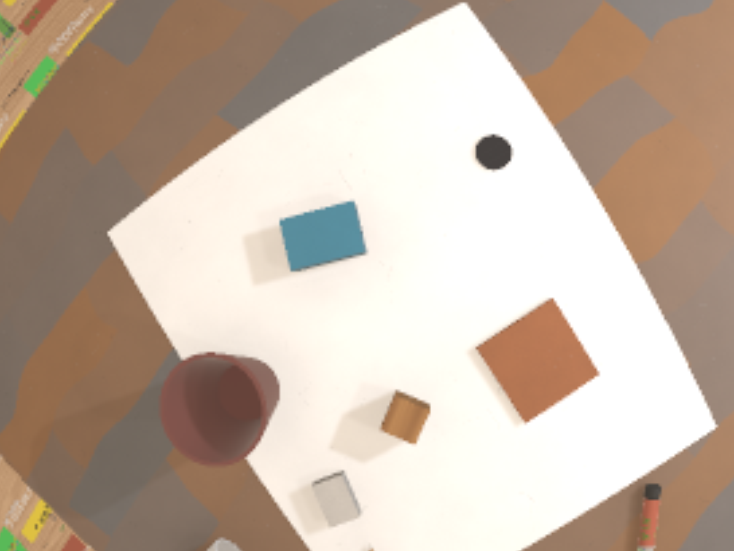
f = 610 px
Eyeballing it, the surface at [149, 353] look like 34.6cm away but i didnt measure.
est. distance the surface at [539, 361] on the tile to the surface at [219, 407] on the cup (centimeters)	22.8
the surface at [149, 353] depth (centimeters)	43.4
